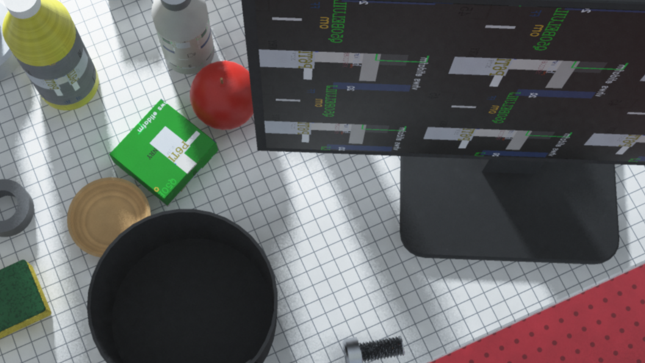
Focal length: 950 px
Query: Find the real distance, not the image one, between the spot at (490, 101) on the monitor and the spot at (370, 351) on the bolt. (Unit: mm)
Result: 278 millimetres
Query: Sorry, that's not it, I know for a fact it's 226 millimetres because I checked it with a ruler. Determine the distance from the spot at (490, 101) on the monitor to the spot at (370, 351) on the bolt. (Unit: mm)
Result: 226 millimetres
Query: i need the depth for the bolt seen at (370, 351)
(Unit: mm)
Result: 738 millimetres
